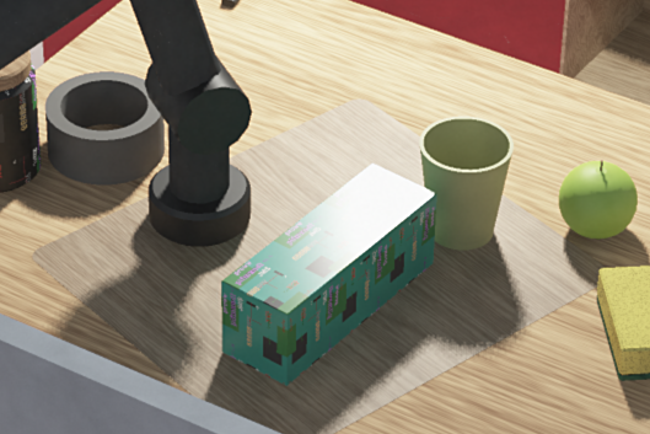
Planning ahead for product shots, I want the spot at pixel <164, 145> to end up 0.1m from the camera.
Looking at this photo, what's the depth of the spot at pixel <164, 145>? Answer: 2.31m.
